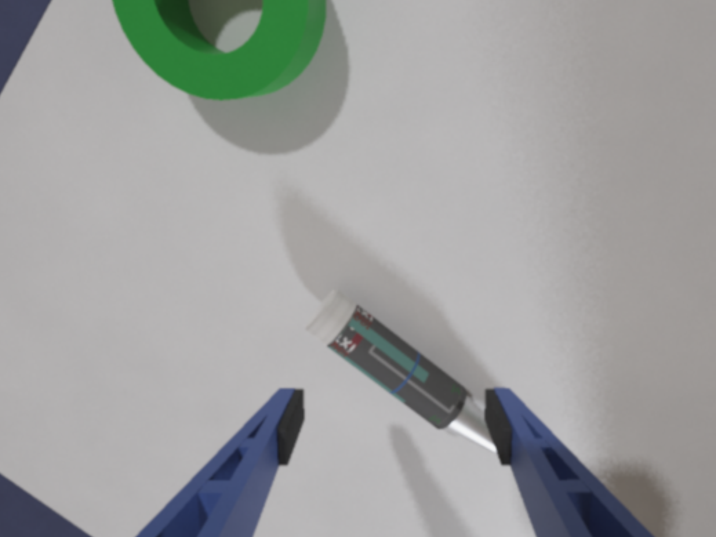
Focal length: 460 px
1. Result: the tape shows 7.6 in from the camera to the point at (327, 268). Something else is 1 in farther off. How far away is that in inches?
8.6 in
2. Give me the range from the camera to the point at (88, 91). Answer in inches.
7.1 in
